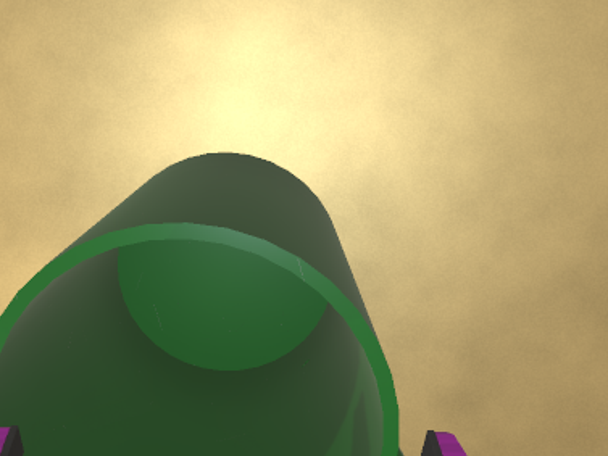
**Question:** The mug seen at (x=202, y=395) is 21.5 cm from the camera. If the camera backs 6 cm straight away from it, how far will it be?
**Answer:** 27.5 cm

